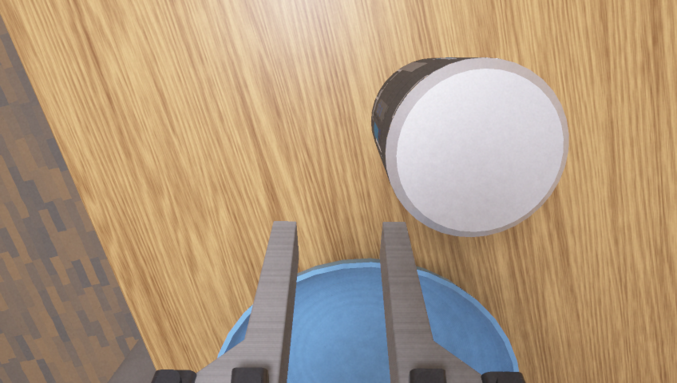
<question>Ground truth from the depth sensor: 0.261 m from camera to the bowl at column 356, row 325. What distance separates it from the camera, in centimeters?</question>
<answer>26.1 cm</answer>
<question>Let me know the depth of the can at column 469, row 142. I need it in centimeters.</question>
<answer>~14.5 cm</answer>
